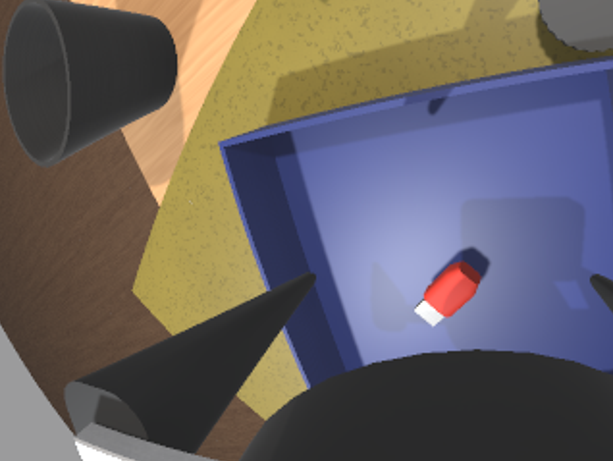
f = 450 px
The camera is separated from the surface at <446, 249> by 21 cm.
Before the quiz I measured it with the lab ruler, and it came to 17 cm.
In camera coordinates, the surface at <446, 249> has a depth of 17 cm.
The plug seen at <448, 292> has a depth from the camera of 16.4 cm.
